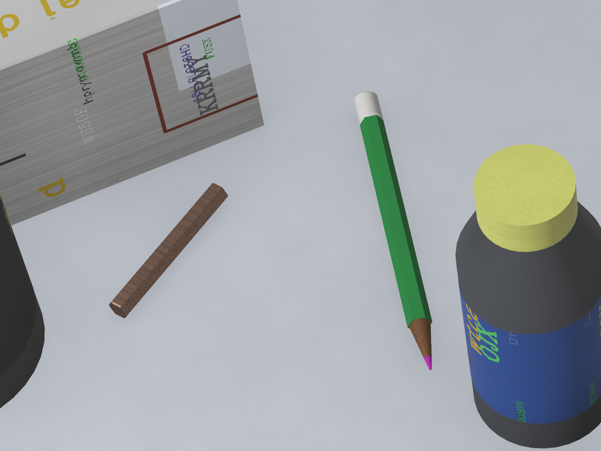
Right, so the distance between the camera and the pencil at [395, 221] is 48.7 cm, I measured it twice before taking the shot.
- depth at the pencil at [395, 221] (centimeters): 48.7
